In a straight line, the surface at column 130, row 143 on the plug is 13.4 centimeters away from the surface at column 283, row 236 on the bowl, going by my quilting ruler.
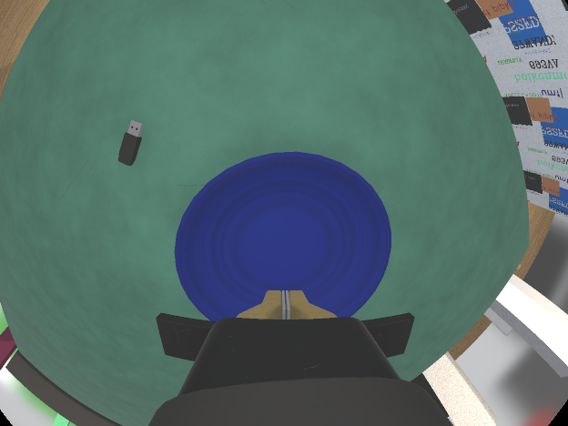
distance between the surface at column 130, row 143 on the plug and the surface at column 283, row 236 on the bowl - 13.4 centimeters
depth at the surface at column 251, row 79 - 12.7 centimeters
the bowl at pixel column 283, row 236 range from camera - 16.4 centimeters
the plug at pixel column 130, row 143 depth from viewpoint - 12.2 centimeters
